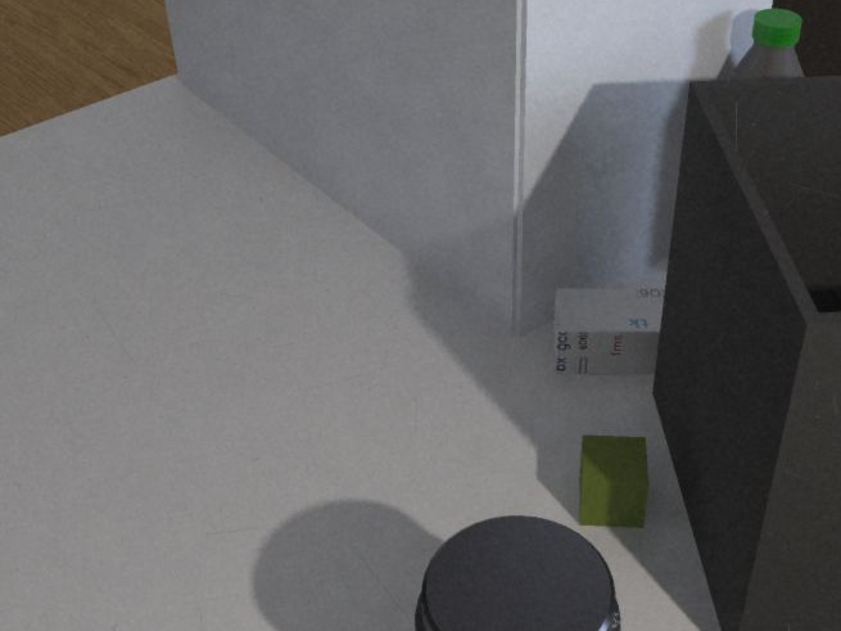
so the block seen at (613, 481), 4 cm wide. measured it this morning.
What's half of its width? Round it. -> 2 cm
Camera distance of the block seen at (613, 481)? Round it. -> 66 cm
